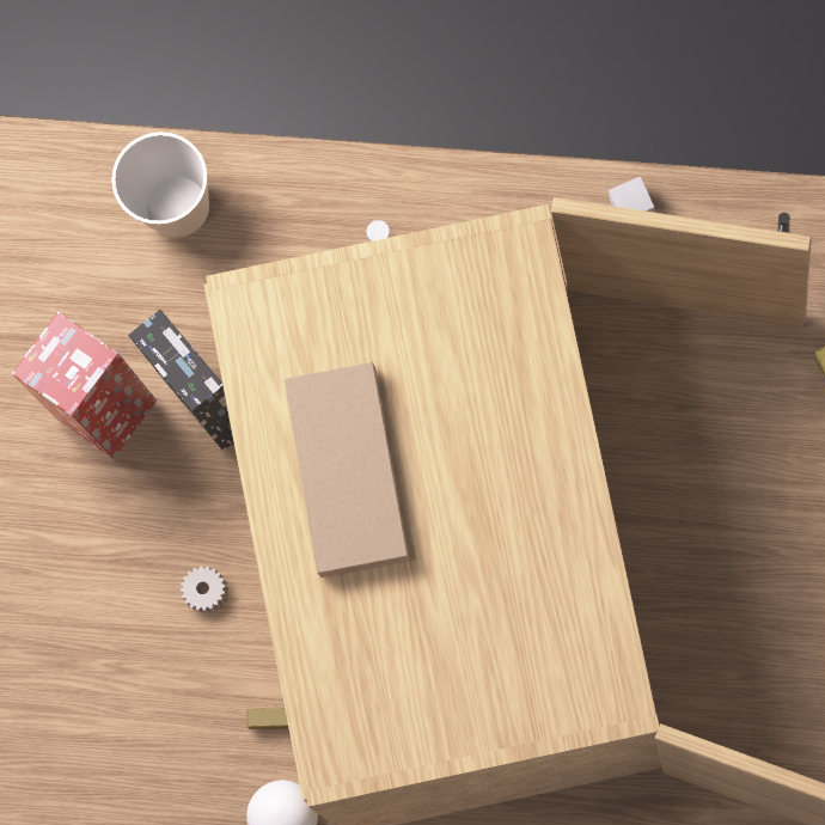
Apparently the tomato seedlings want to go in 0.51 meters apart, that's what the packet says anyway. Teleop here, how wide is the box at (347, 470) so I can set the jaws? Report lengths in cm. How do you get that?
Depth ≈ 283.5 cm
Edge pixels: (301, 477), (391, 461)
Size in pixels = √((391 − 301)² + (477 − 461)²) = 91 px
Focal length ≈ 3220 px
Real size = depth × size in pixels ÷ focal length = 283.5 × 91 ÷ 3220 = 8.0 cm
